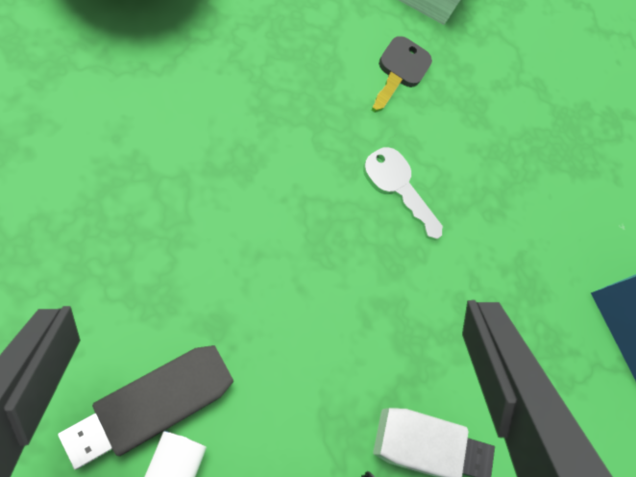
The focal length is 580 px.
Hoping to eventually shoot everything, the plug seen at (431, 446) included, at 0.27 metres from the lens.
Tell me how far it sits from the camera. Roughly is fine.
0.2 metres
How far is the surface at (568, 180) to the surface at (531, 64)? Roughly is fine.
0.06 metres
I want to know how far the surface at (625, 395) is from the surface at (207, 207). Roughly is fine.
0.18 metres
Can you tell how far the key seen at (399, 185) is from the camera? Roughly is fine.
0.24 metres
